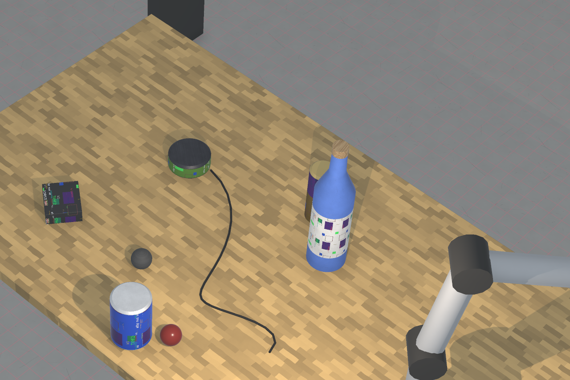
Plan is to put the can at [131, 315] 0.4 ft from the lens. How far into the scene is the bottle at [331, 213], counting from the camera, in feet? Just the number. 8.9
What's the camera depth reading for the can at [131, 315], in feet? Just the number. 8.5
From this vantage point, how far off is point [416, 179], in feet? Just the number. 13.4
